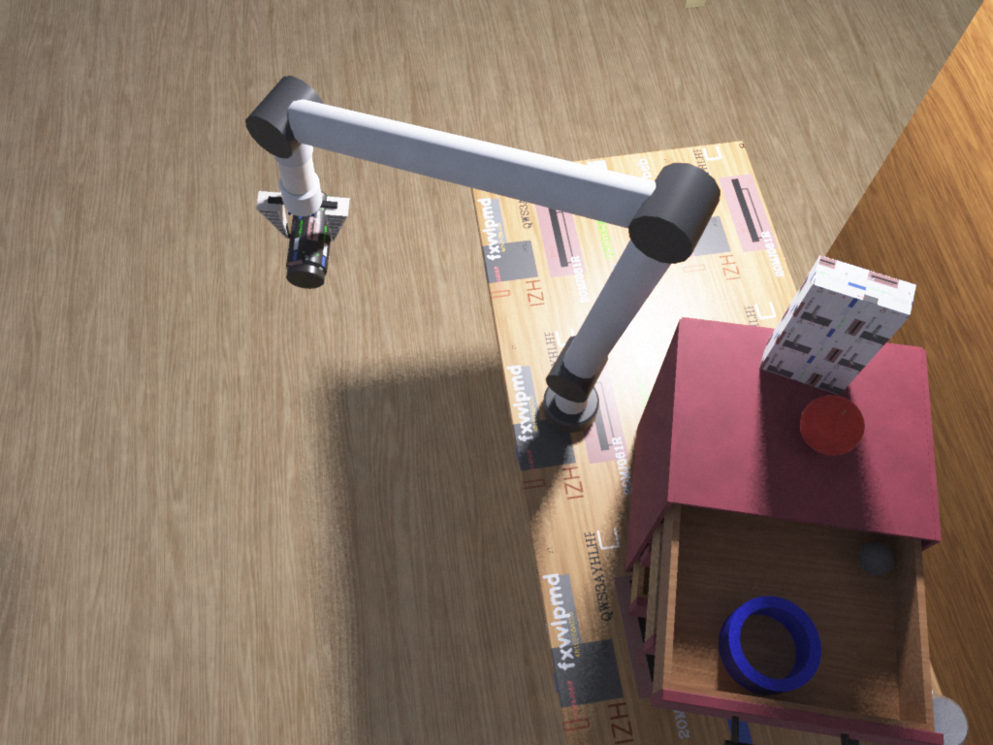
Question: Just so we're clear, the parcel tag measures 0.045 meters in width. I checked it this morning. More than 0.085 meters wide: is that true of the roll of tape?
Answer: yes

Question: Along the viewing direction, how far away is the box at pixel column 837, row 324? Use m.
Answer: about 0.878 meters

